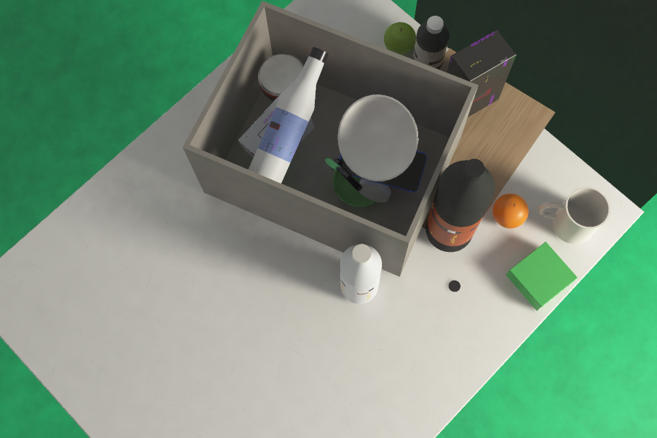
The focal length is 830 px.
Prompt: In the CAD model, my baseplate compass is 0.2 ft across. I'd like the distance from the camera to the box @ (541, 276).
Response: Approx. 4.8 ft

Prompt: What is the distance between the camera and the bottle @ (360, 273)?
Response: Approx. 4.4 ft

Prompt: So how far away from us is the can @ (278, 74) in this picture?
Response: Approx. 4.9 ft

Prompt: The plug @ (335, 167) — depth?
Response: Approx. 4.6 ft

